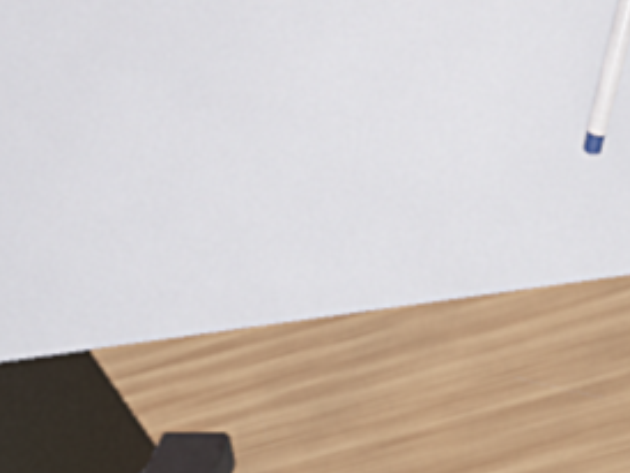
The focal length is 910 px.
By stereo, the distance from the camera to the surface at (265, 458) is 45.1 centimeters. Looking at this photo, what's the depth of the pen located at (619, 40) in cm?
That's 31.7 centimeters.
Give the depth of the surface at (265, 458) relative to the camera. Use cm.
Using the given value, 45.1 centimeters.
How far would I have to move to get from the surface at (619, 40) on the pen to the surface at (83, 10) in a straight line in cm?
It comes to 19.5 centimeters.
